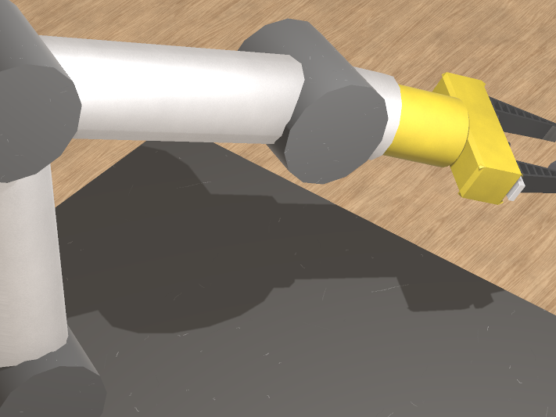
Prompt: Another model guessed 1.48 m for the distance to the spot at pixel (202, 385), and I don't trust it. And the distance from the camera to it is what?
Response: roughly 1.63 m

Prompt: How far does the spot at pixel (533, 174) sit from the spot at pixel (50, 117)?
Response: roughly 0.49 m

